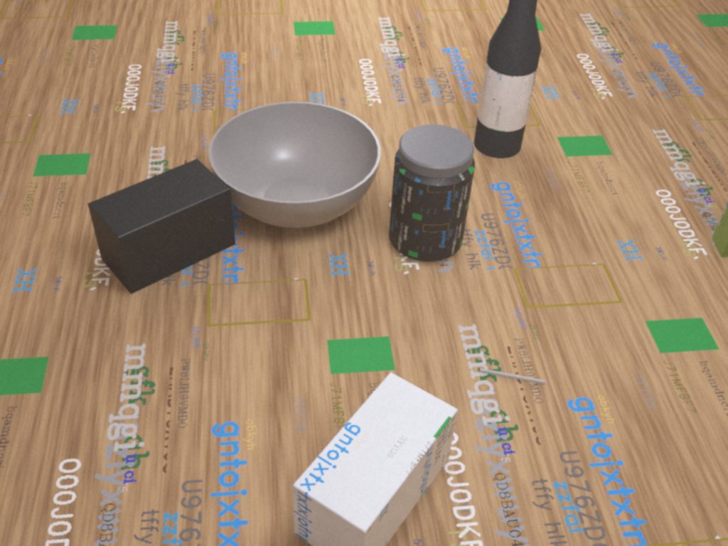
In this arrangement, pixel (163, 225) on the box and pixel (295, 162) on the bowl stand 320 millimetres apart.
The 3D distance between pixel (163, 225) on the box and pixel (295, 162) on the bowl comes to 320 millimetres.
